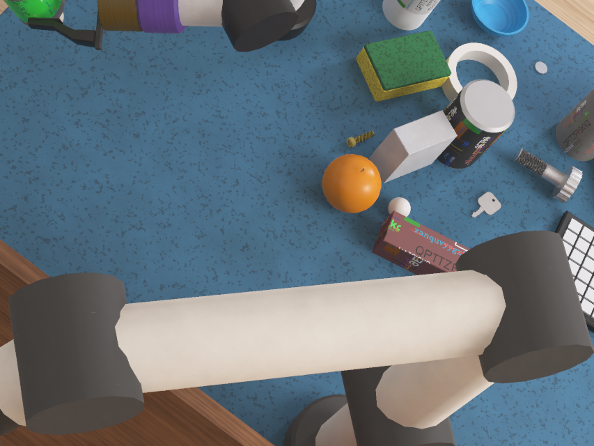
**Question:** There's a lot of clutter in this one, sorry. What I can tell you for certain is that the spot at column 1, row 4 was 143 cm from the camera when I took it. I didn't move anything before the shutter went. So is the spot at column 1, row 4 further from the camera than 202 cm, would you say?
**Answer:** no

